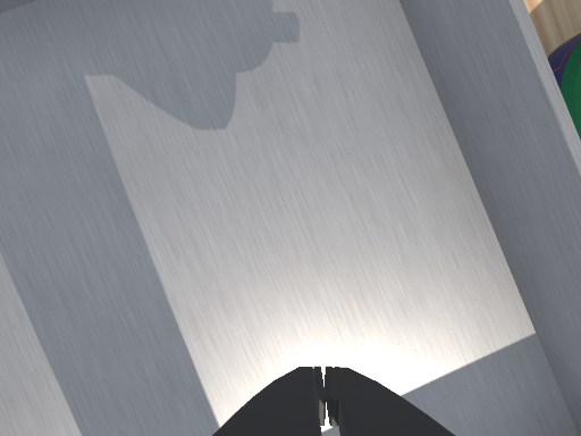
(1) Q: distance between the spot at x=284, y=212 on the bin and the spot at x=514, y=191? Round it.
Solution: about 10 cm
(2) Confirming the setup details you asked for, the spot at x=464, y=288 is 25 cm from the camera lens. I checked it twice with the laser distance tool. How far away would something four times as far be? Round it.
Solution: 100 cm
